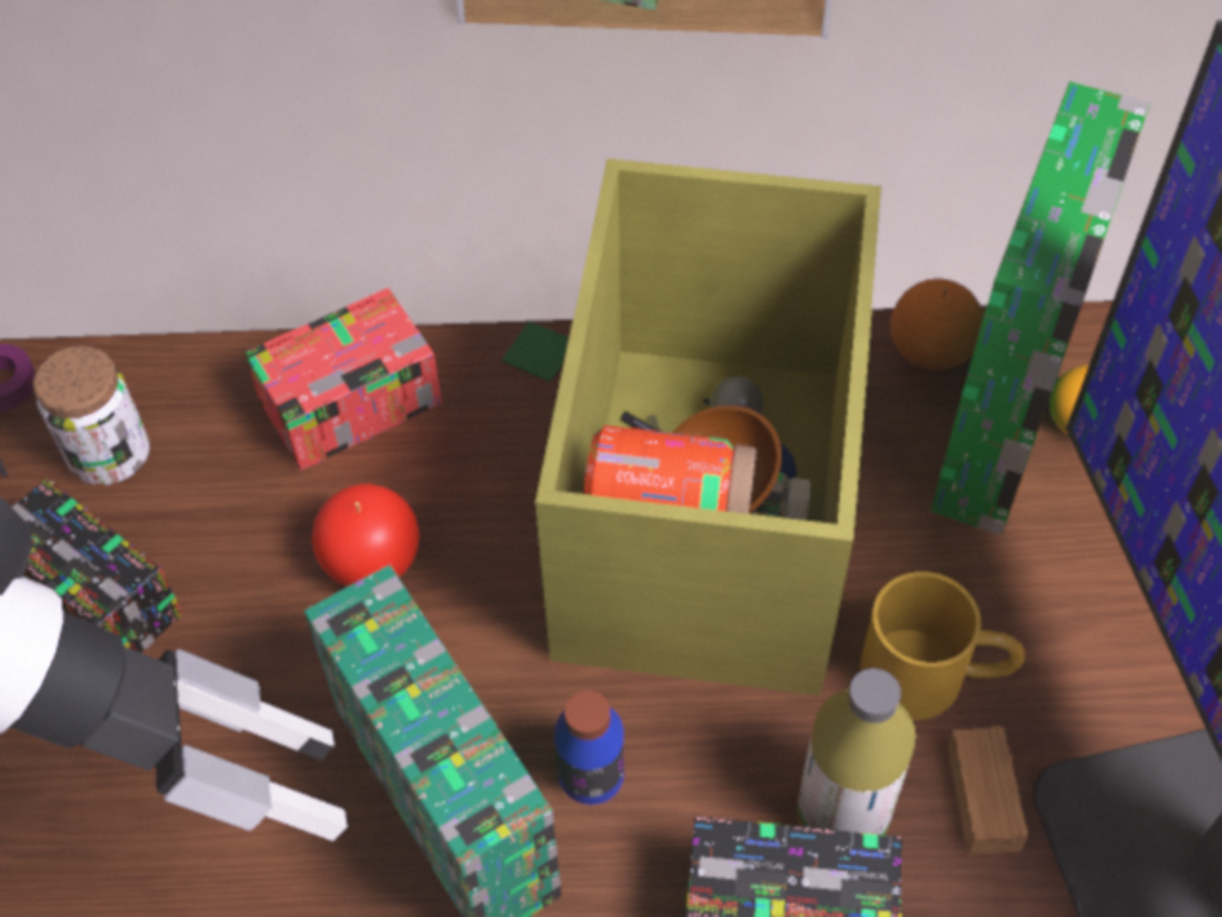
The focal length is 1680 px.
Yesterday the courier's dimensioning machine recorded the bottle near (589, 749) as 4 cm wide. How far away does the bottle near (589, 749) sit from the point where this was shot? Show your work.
True span ≈ 4.0 cm (as stated)
Opposite edges: (556, 747), (623, 747)
Span in the image = 623 − 556 = 67 px
Depth = focal length × true span ÷ span in the image = 1680 × 4.0 ÷ 67 = 100.3 cm
